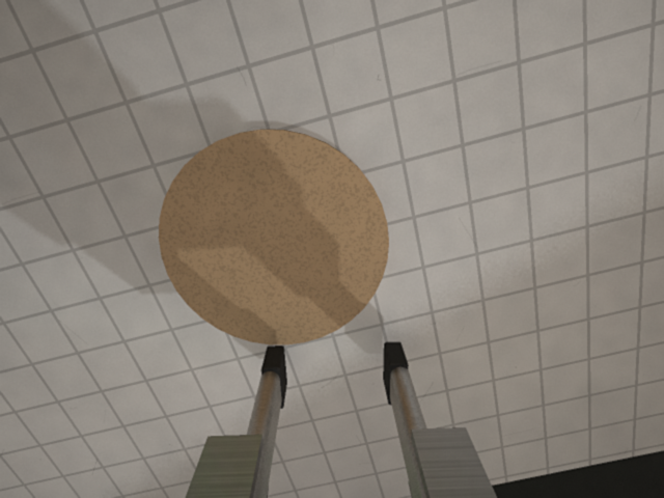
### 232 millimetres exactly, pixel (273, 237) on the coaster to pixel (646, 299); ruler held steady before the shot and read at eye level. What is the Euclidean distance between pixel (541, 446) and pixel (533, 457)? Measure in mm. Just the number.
11

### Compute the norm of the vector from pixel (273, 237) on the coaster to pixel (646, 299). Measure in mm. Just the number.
232

